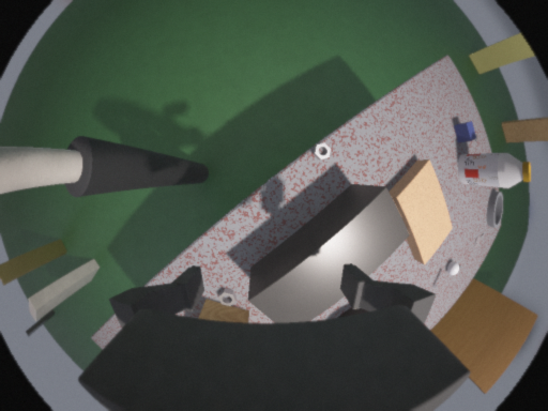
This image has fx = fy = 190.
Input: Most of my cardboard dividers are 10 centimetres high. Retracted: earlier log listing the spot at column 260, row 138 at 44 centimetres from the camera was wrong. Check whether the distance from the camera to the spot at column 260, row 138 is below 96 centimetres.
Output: Yes.
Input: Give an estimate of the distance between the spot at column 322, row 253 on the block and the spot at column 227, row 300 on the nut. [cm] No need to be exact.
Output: 15 centimetres.
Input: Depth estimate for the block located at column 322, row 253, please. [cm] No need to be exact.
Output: 14 centimetres.
